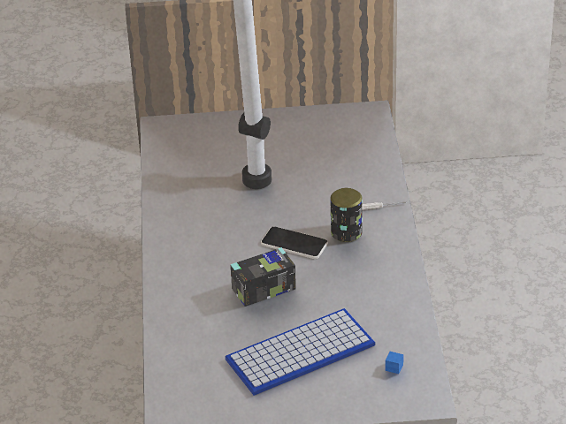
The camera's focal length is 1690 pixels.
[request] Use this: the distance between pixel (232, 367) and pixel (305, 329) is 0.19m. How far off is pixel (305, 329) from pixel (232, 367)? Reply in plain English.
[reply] The stated value is 0.19m.
